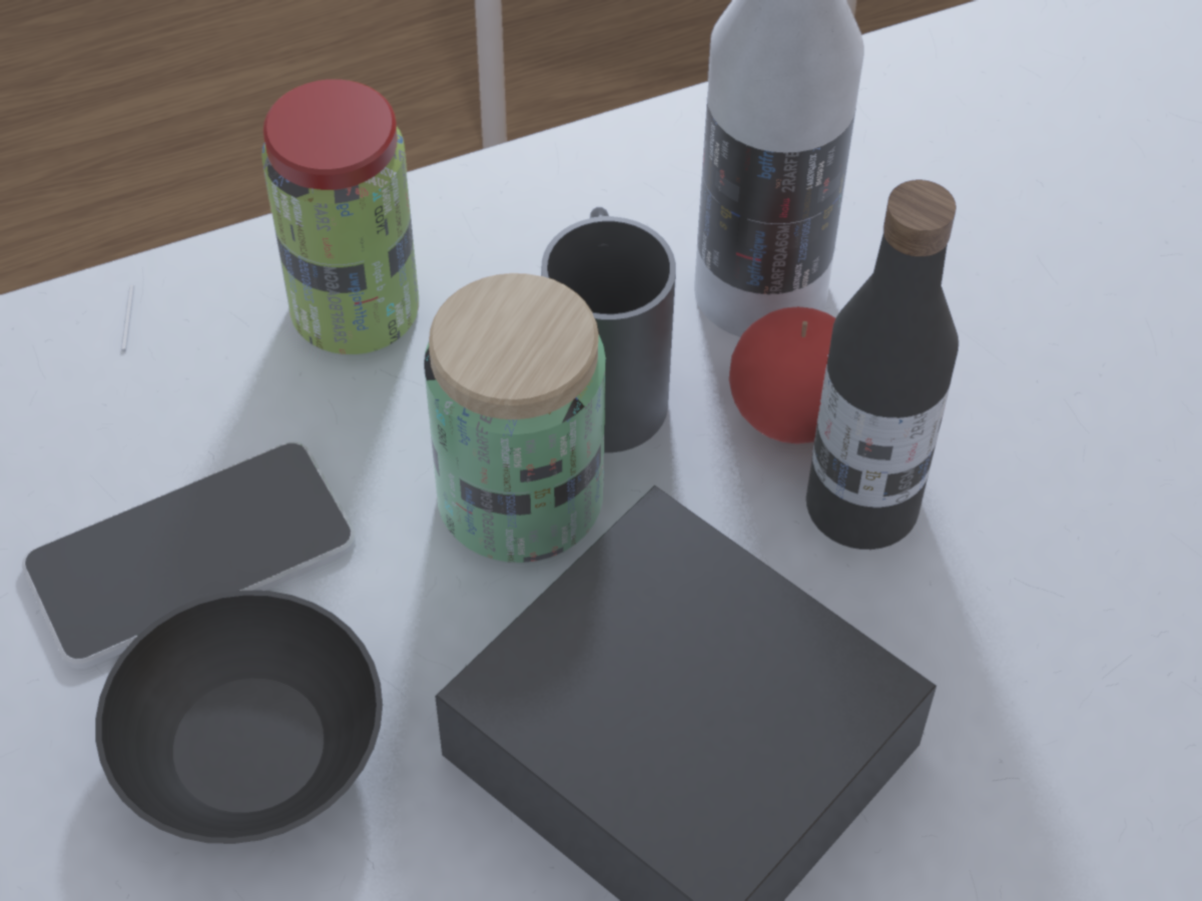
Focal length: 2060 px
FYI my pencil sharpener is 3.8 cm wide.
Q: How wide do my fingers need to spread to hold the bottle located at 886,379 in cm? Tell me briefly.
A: About 5.8 cm across.
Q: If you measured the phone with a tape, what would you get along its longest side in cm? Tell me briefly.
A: 15.8 cm or so.
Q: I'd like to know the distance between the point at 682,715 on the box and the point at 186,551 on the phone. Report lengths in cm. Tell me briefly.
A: Close to 28.2 cm.
